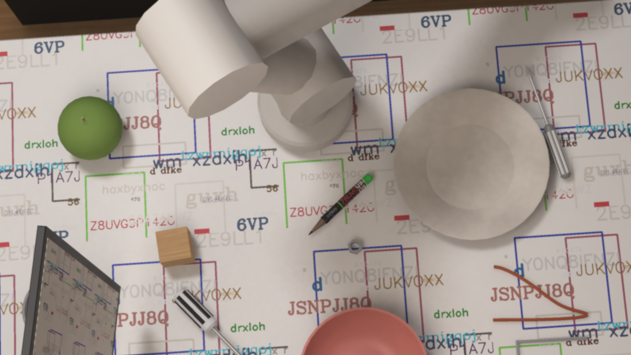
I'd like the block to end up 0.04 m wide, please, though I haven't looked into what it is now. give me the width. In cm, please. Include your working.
Depth ≈ 153.4 cm
Edges: (158, 250), (192, 244)
Size in pixels = √((192 − 158)² + (250 − 244)²) = 35 px
Focal length ≈ 1290 px
Actual size = depth × size in pixels ÷ focal length = 153.4 × 35 ÷ 1290 = 4.2 cm
